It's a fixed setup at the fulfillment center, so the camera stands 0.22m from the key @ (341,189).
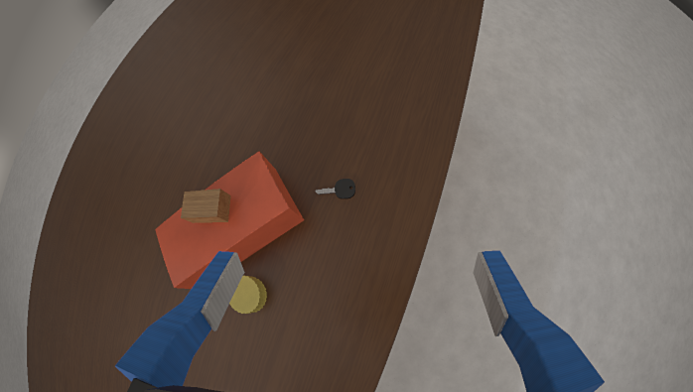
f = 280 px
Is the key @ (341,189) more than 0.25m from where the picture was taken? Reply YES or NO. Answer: NO.
